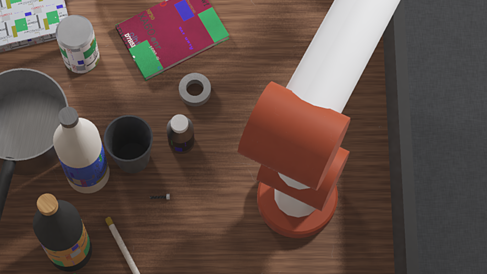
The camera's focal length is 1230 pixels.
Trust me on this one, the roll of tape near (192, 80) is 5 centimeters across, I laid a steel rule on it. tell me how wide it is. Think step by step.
Real size: about 5.0 cm (given)
So the width is 5.0 cm.
